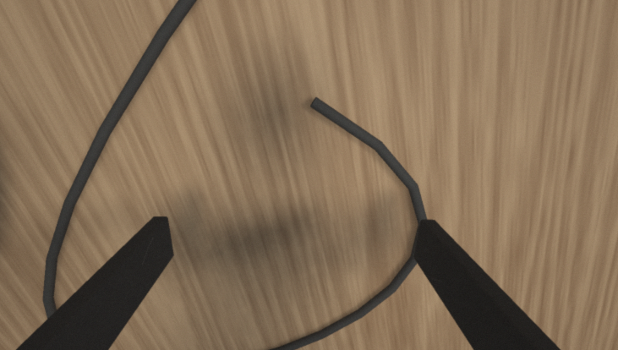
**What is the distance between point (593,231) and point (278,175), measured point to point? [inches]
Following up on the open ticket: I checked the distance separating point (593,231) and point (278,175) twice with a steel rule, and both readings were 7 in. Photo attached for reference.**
7 in

